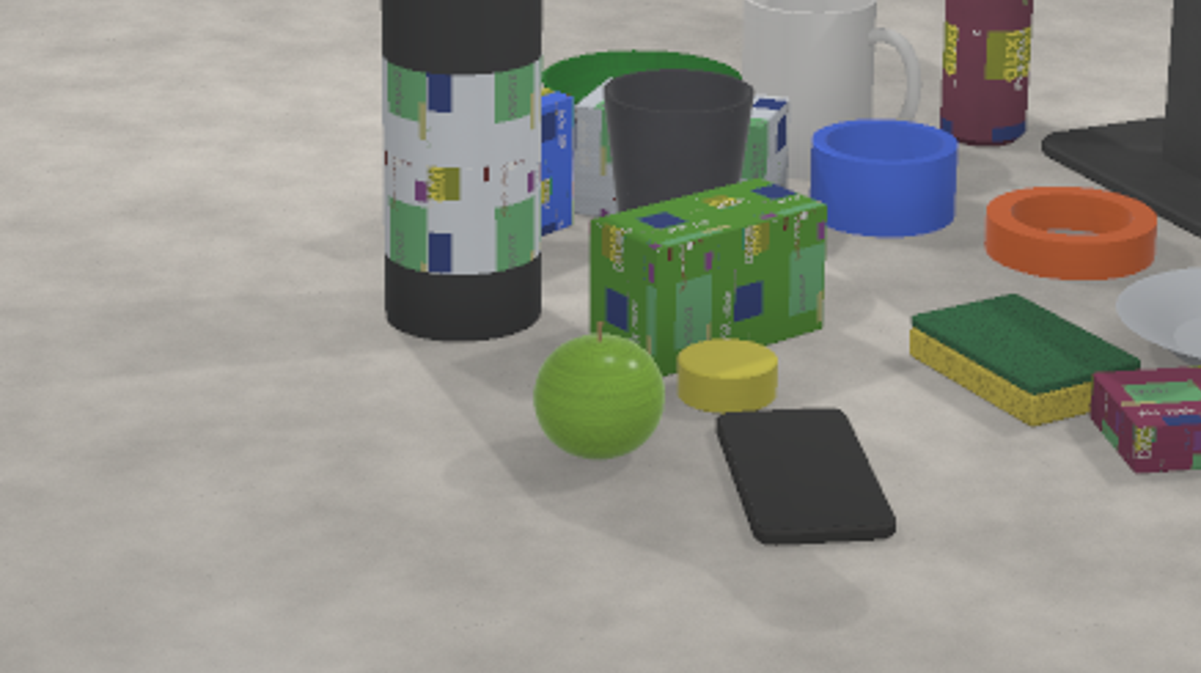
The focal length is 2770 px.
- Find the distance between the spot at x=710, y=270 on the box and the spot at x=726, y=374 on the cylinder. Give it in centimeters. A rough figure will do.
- 7 cm
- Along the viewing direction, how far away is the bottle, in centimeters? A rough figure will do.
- 150 cm
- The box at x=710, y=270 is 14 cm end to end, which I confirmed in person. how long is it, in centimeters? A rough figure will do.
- 14 cm
